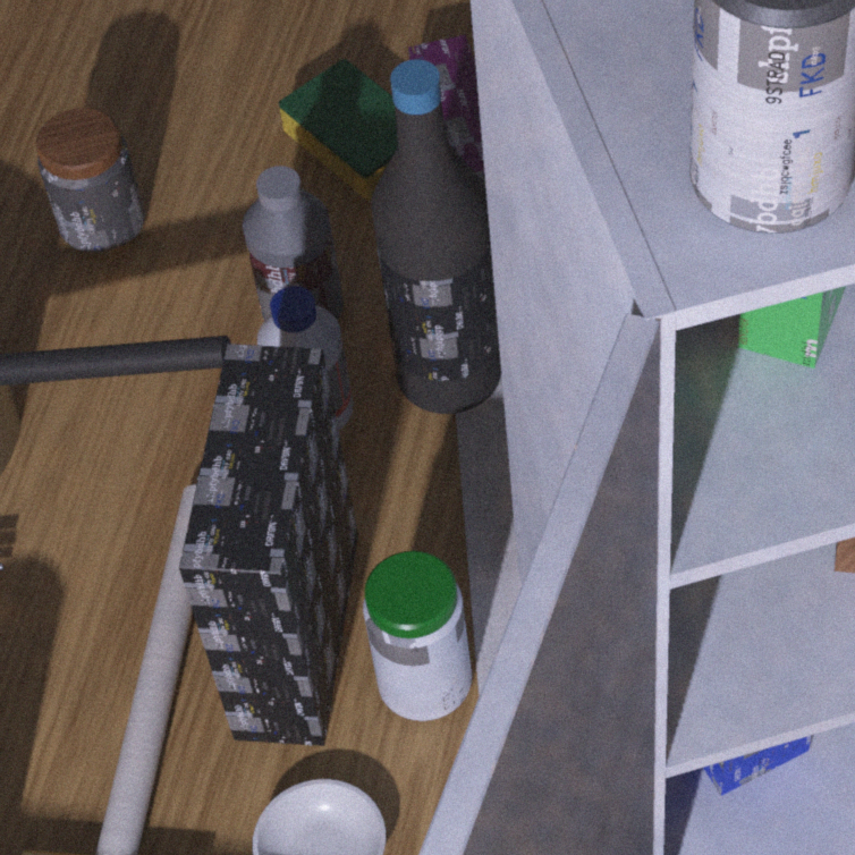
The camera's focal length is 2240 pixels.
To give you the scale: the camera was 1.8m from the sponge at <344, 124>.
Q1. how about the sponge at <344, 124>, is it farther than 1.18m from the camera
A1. yes

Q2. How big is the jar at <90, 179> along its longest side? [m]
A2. 0.11m

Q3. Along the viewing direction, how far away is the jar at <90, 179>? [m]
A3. 1.7m

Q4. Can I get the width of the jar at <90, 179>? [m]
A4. 0.07m

